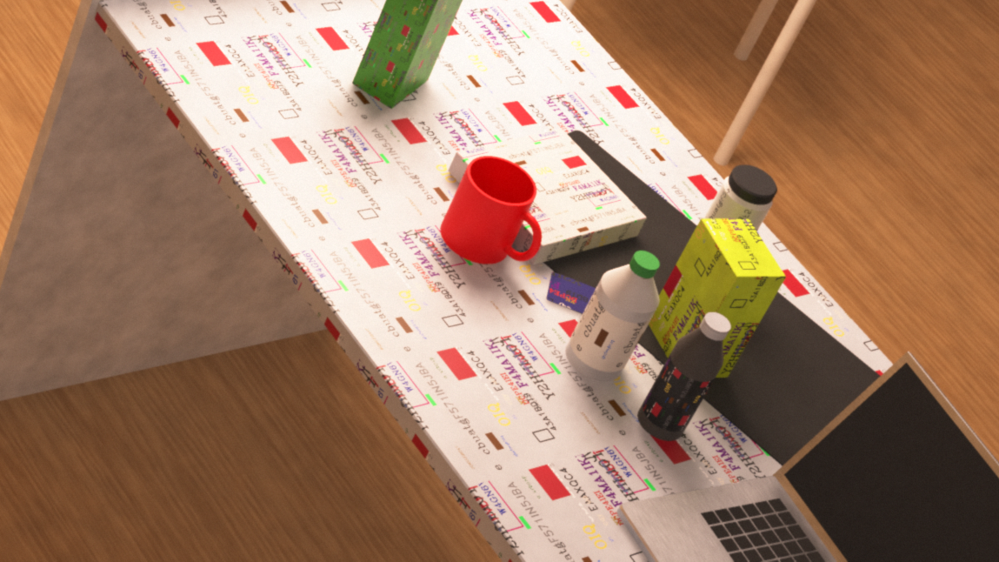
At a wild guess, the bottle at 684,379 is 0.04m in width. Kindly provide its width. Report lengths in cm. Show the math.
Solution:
Depth ≈ 257.6 cm
Edges: (665, 362), (708, 388)
Size in the image = √((708 - 665)² + (388 - 362)²) = 50 px
Focal length ≈ 2400 px
Real size = depth × size in the image / focal length = 257.6 × 50 / 2400 = 5.4 cm
